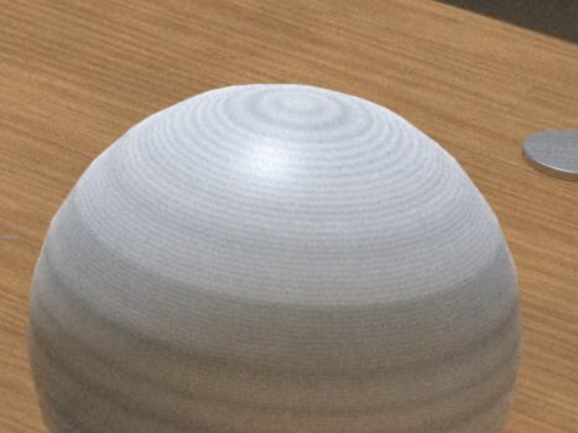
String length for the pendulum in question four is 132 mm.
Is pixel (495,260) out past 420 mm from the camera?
No.
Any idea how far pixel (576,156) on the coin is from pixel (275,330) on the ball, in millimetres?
185 mm.
